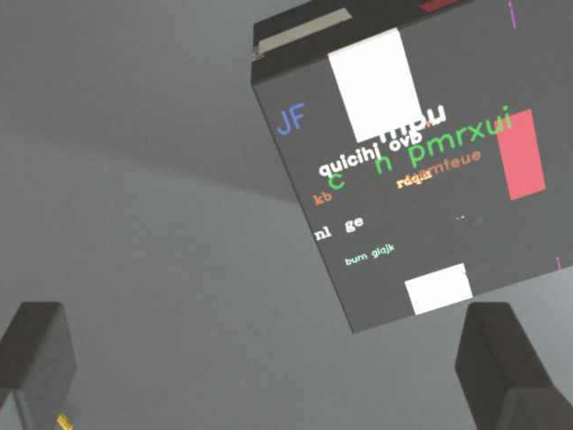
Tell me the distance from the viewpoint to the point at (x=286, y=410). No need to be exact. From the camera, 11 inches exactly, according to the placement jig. 11 inches.
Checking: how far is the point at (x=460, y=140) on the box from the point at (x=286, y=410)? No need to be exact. Approximately 7 inches.
